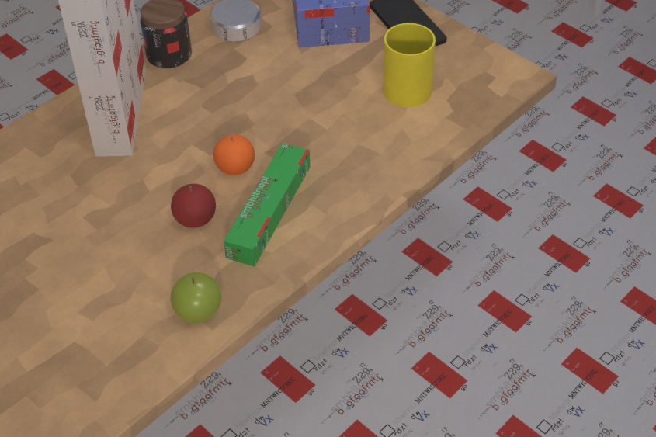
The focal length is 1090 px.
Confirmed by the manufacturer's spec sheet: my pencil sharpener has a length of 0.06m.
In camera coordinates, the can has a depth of 1.81m.
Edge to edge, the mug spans 0.08m.
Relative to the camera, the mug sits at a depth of 1.66m.
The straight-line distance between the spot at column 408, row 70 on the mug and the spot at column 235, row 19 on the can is 0.33m.
